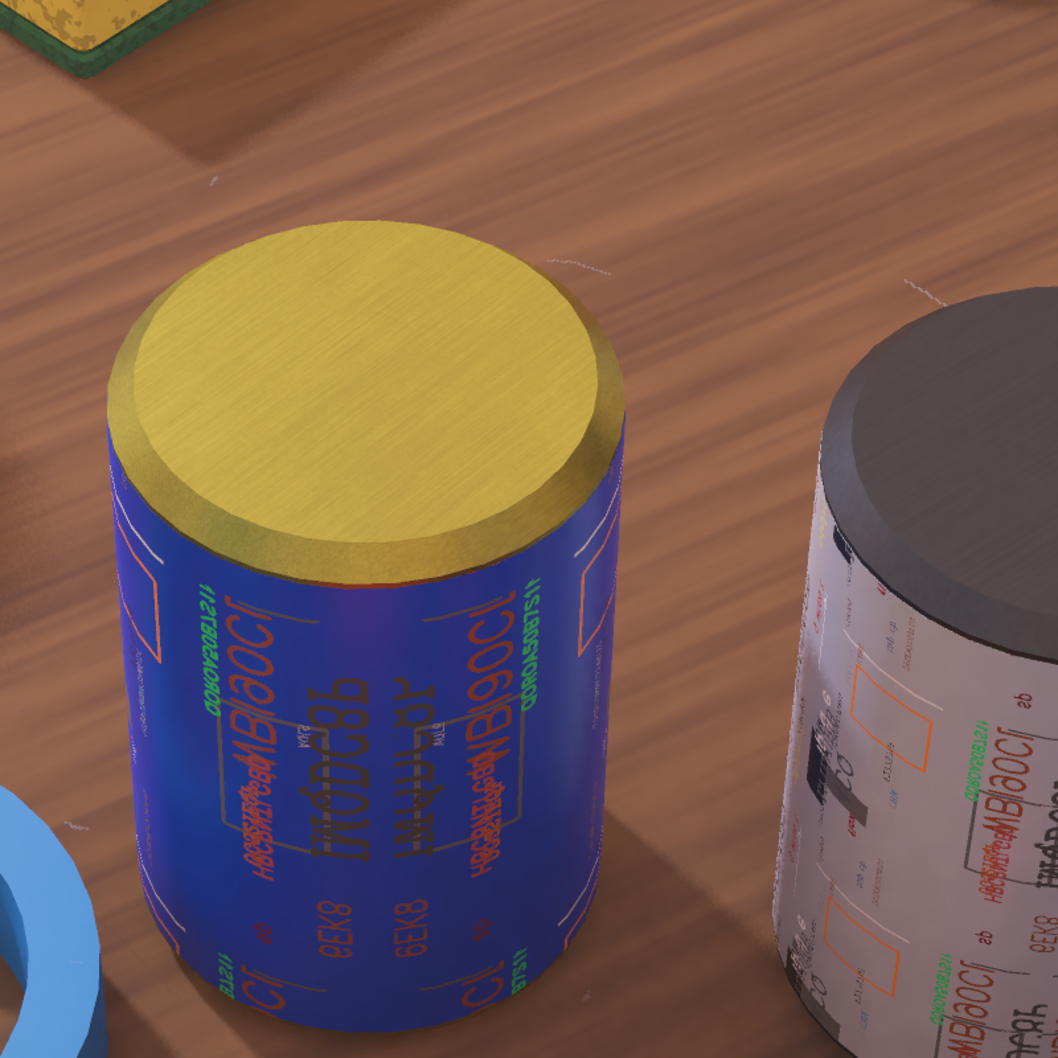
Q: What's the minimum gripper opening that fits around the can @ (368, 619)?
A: approx. 7.2cm
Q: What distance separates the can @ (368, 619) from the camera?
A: approx. 56.6cm
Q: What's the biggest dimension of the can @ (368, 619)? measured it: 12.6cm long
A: 12.6cm
